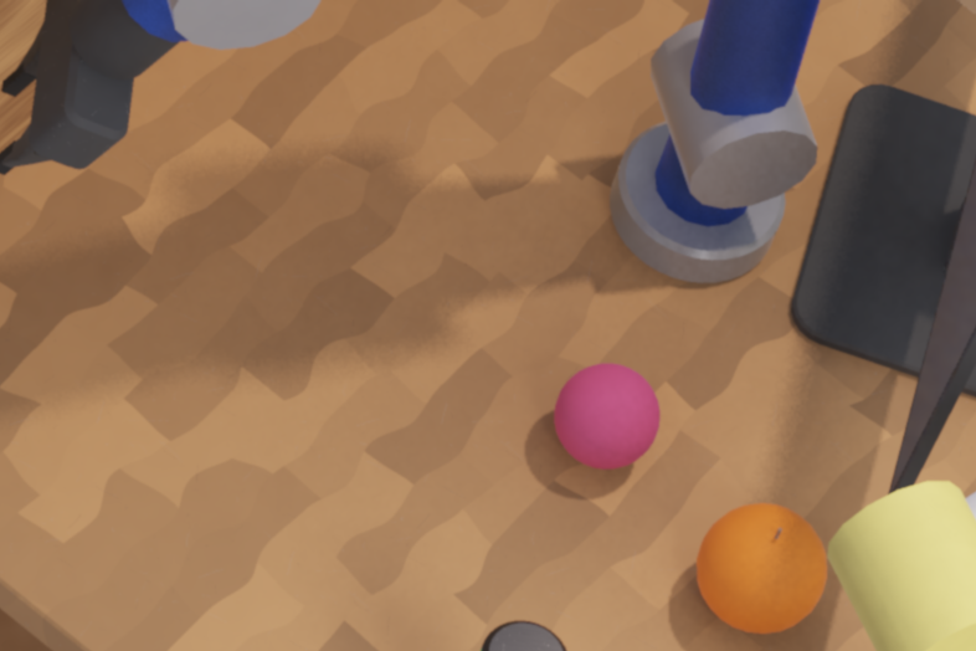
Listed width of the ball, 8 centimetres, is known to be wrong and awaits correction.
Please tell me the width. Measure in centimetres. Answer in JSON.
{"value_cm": 7}
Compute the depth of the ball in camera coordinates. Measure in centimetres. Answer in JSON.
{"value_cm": 299}
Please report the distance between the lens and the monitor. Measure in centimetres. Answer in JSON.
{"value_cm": 319}
